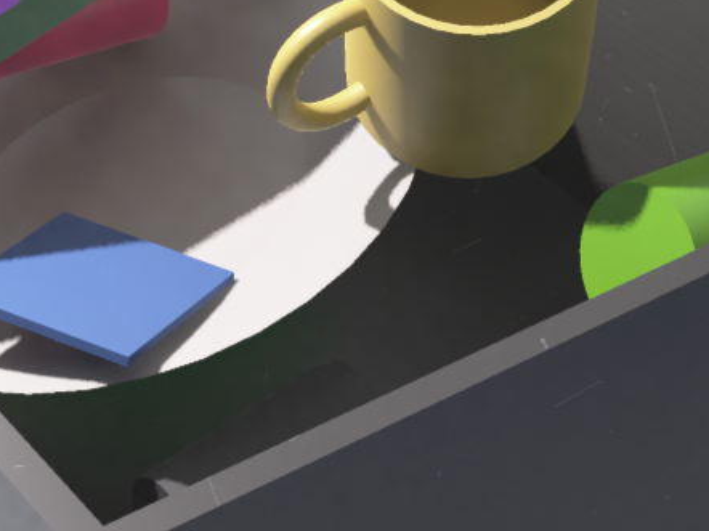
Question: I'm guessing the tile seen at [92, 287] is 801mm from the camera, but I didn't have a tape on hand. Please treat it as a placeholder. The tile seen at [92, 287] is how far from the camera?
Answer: I'd say 800mm.

